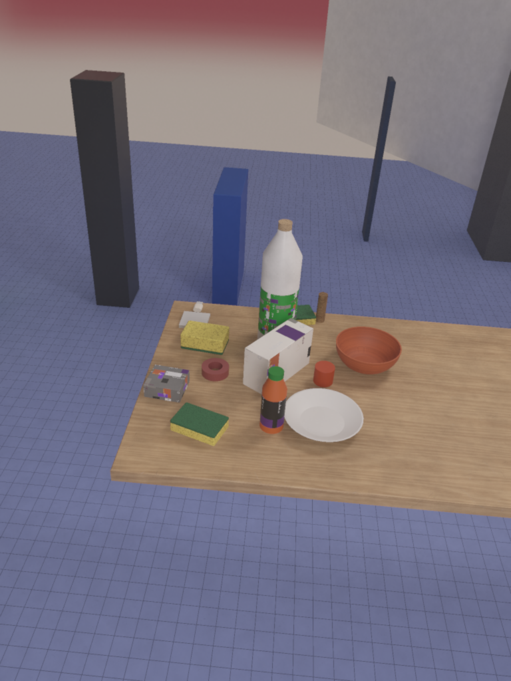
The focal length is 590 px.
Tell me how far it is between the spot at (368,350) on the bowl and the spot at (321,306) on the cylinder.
My estimate is 0.17 metres.
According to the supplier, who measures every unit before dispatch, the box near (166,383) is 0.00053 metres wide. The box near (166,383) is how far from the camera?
Roughly 1.22 metres.
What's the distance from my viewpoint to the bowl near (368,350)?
The camera is 1.4 metres from the bowl near (368,350).
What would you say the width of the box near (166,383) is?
0.00053 metres can't be right. It looks like about 0.08 metres.
